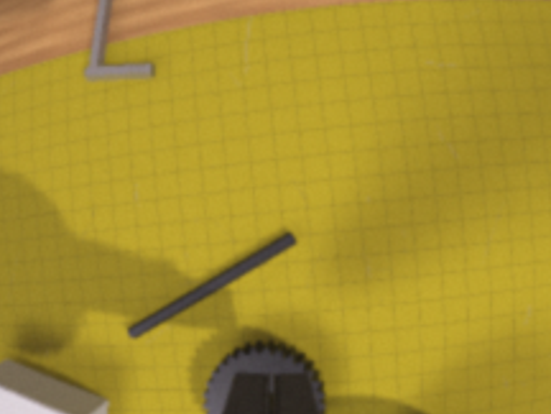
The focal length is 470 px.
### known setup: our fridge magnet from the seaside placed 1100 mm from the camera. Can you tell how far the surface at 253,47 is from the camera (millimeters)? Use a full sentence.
The range from the camera to the surface at 253,47 is 166 mm.

